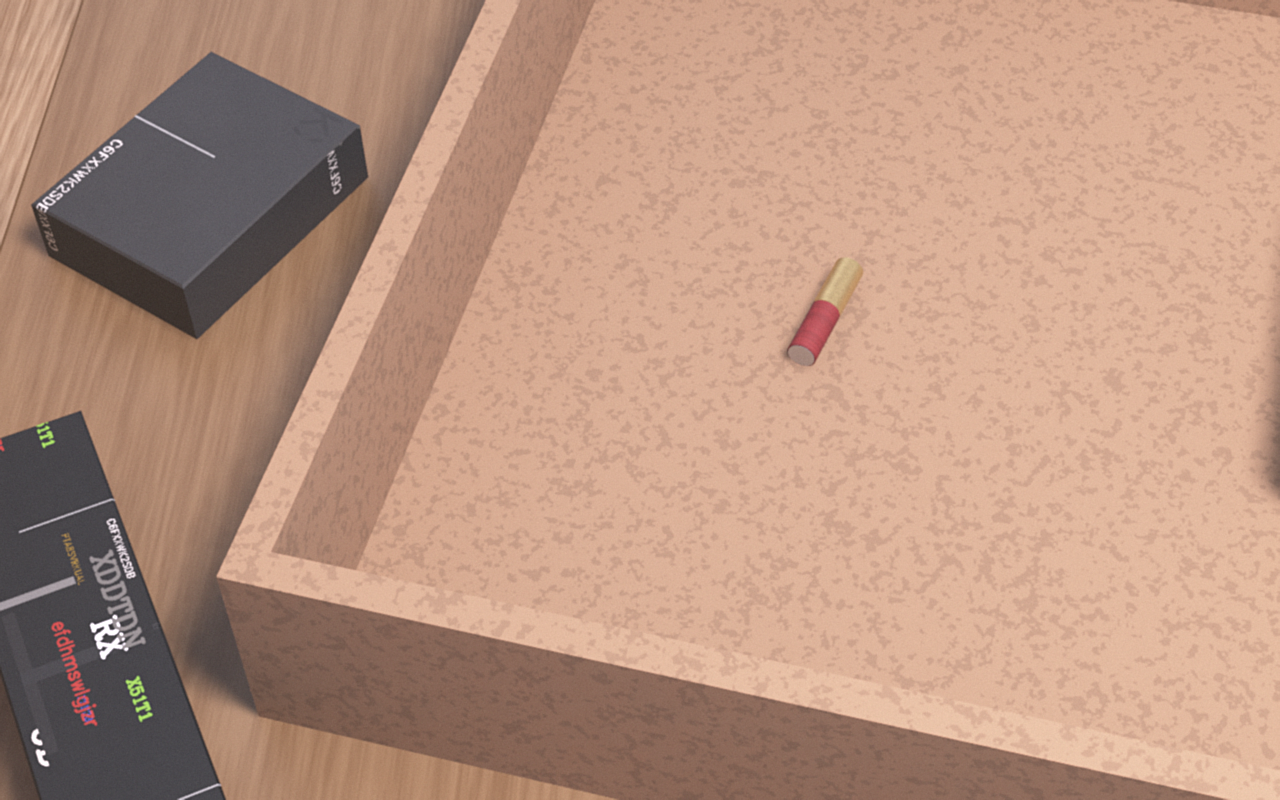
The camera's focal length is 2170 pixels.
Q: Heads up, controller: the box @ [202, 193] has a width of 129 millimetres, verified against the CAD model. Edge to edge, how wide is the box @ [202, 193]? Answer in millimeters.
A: 129 millimetres
